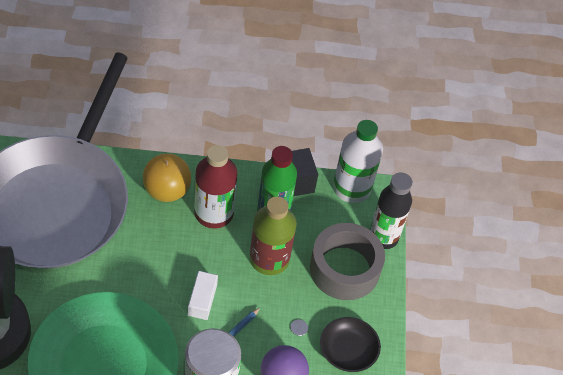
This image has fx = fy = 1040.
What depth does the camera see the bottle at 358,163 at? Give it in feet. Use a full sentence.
The camera sees the bottle at 358,163 at a depth of 5.1ft.

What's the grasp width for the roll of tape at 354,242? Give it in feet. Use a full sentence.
In reality, the roll of tape at 354,242 is 0.3ft wide.

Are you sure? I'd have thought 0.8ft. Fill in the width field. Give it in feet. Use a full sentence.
The width of the roll of tape at 354,242 is 0.3ft.

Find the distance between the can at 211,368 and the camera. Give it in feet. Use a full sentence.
The z-distance from the camera to the can at 211,368 is 4.4ft.

